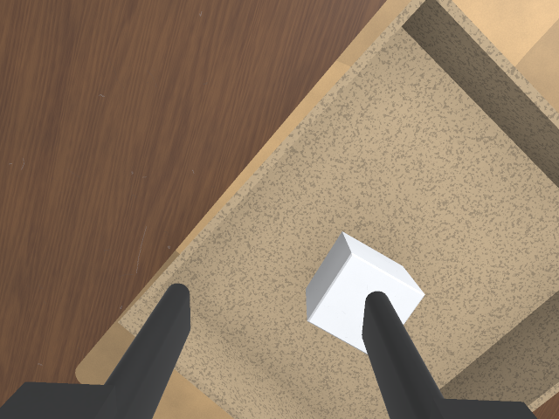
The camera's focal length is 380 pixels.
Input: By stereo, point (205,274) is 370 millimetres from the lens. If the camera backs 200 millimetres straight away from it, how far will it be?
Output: 570 millimetres
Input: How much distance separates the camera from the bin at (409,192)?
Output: About 345 millimetres
